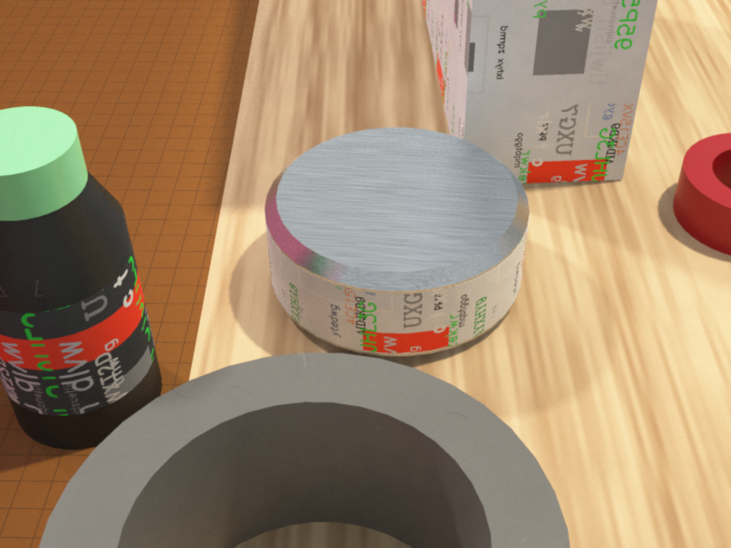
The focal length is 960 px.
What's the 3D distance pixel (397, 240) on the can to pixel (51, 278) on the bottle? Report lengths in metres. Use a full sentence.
The segment joining pixel (397, 240) on the can and pixel (51, 278) on the bottle has a length of 0.102 metres.

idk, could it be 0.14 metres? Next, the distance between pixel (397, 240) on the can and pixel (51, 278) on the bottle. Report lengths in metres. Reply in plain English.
Straight-line distance, pixel (397, 240) on the can to pixel (51, 278) on the bottle: 0.102 metres.

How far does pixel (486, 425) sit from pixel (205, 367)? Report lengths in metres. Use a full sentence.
The direct distance between pixel (205, 367) and pixel (486, 425) works out to 0.112 metres.

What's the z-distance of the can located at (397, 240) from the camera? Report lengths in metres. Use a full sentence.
The z-distance from the camera to the can located at (397, 240) is 0.288 metres.

